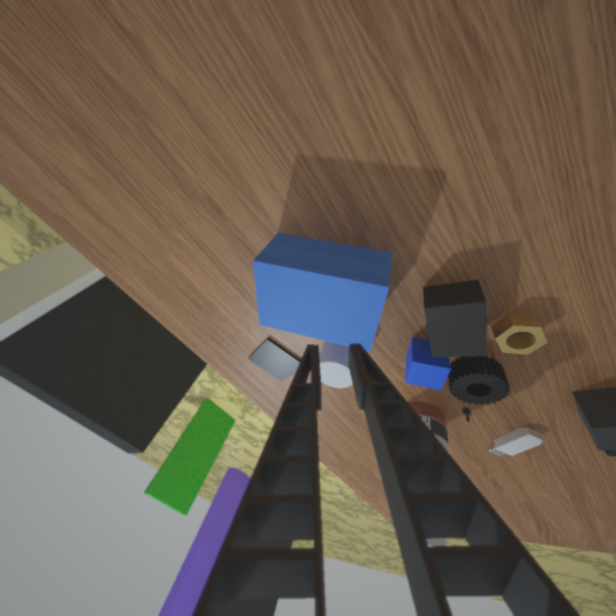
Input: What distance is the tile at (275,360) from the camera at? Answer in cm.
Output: ~29.1 cm
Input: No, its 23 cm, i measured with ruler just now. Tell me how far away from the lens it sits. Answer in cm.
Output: 23 cm
